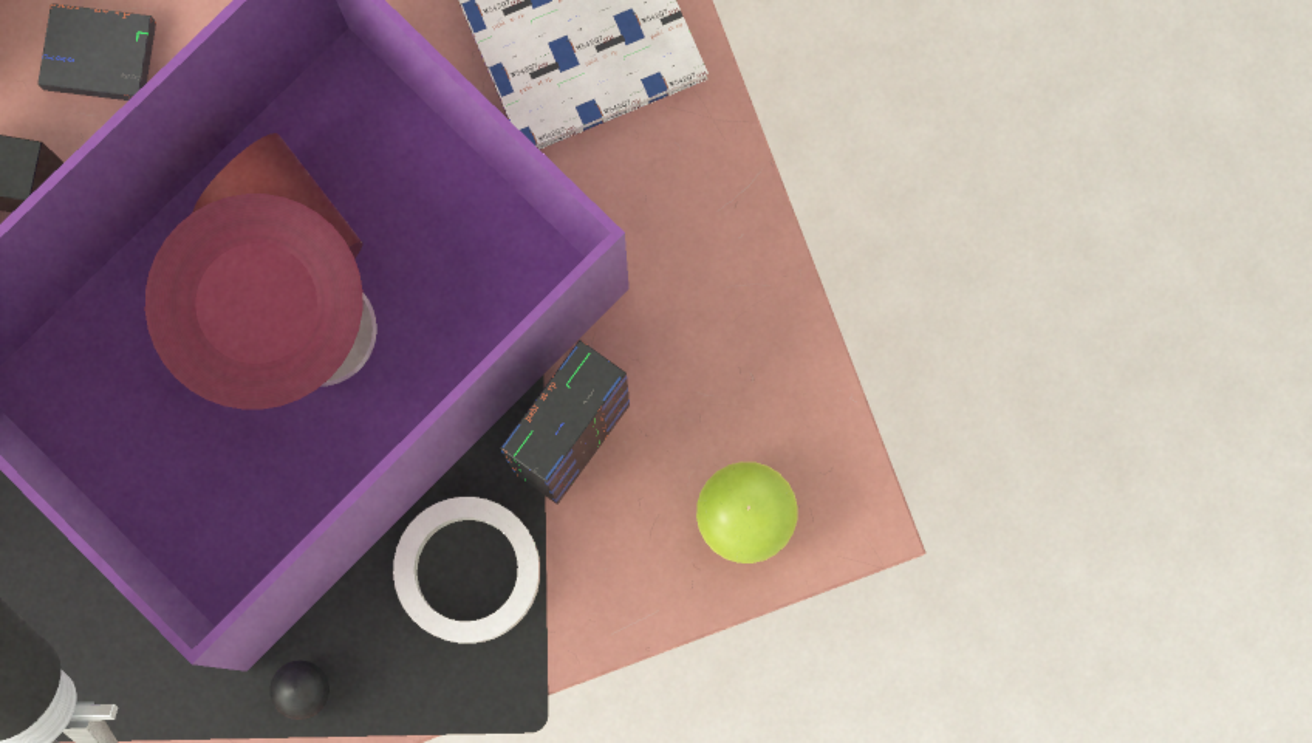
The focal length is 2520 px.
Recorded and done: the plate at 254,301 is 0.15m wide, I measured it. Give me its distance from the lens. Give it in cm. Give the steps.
Real size = 15.0 cm (your figure)
Endpoints: (146, 301), (361, 301)
Size in pixels = 361 − 146 = 215 px
Depth = focal length × real size ÷ size in pixels = 2520 × 15.0 ÷ 215 = 175.8 cm
